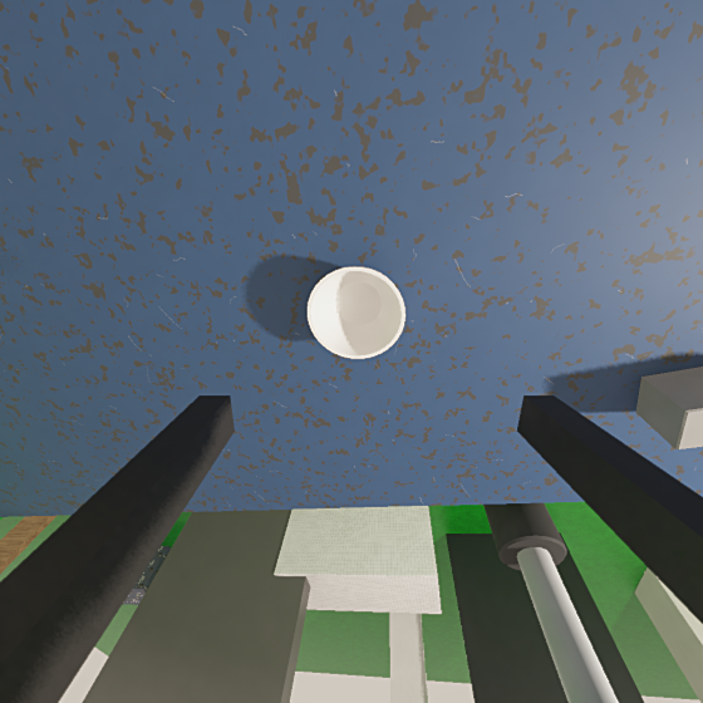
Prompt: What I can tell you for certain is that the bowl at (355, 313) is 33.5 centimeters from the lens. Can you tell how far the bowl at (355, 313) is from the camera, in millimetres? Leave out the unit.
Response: 335

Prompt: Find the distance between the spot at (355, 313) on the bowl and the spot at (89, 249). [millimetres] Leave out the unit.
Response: 300

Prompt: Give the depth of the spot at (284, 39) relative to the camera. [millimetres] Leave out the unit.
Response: 234

